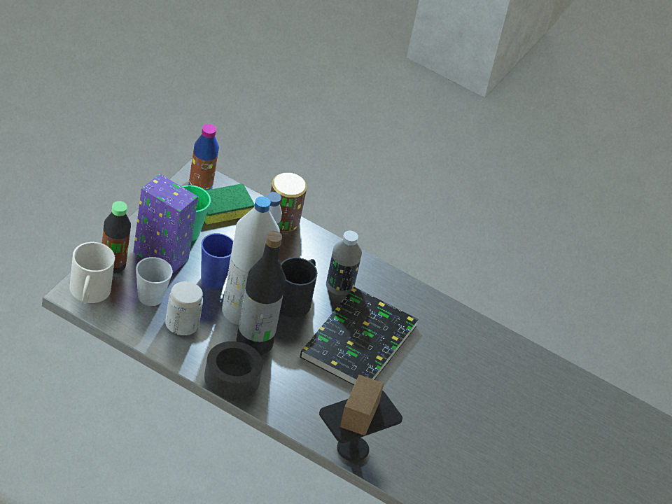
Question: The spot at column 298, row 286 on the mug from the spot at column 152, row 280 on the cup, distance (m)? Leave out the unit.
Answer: 0.3

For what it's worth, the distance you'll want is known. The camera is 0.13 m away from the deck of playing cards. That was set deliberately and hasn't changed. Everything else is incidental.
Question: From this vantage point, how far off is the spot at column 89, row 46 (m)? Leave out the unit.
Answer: 6.77

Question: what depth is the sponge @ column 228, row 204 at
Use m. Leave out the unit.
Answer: 5.04

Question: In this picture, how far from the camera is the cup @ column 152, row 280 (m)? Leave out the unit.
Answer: 4.86

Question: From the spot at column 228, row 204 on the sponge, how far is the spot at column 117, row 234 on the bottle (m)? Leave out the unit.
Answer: 0.32

